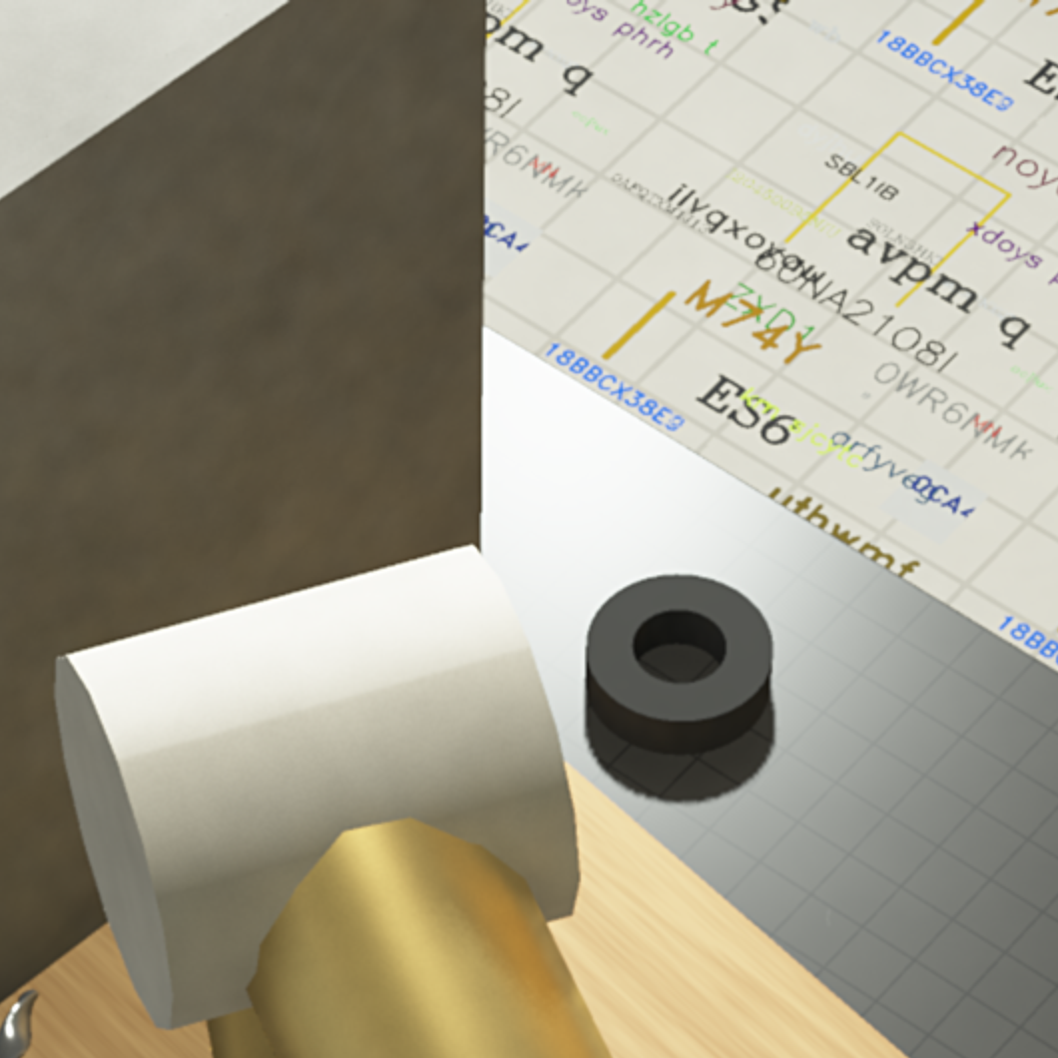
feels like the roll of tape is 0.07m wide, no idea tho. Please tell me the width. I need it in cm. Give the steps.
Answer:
Depth ≈ 198.4 cm
Edge pixels: (585, 663), (771, 663)
Apparent size = 771 - 585 = 186 px
Focal length ≈ 5890 px
True size = depth × apparent size / focal length = 198.4 × 186 / 5890 = 6.3 cm
